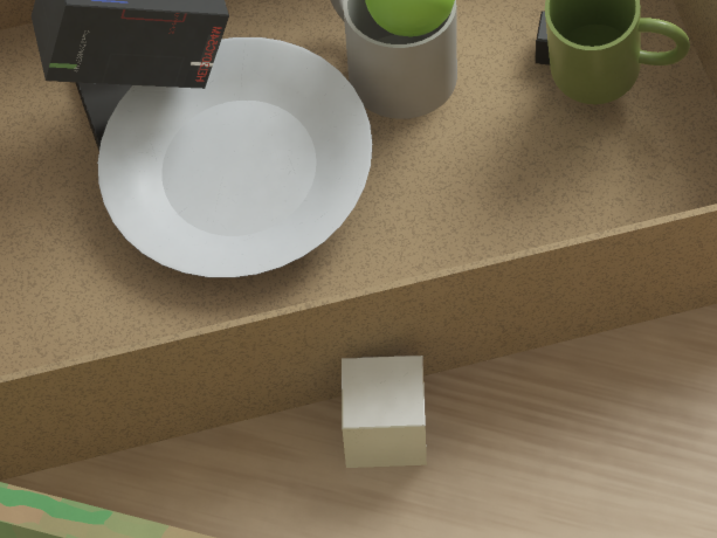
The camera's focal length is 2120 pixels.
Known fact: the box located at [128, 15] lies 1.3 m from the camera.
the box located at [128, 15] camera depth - 1.3 m
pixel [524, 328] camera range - 1.27 m
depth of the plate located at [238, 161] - 1.37 m
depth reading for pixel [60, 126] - 1.41 m
